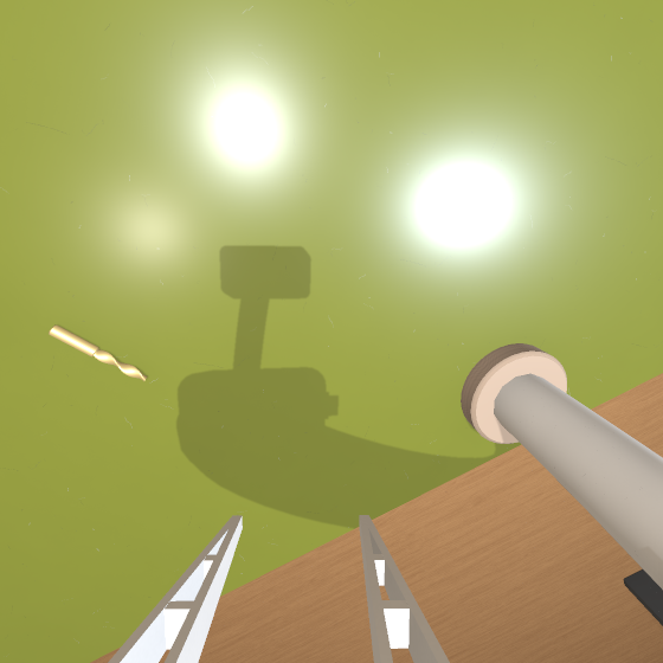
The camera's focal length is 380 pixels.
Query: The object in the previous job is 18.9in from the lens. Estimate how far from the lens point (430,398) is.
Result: Close to 13in.
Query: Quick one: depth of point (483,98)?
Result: It's about 10in away.
